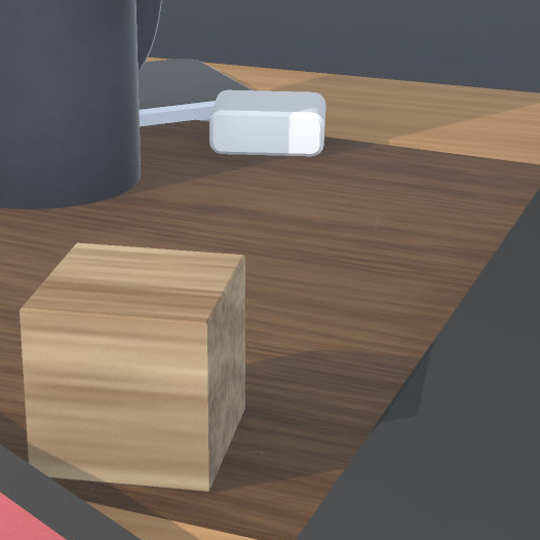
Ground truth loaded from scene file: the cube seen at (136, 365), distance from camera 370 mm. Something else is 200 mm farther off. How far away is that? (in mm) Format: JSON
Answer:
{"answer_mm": 570}
